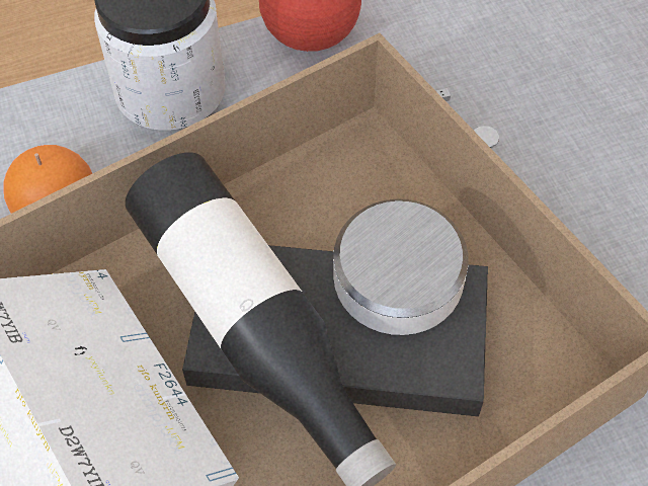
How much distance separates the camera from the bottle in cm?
57.9 cm
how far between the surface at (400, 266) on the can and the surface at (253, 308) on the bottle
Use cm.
10.1 cm
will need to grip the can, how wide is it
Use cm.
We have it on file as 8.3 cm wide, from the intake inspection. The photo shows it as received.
8.3 cm
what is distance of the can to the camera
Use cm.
62 cm
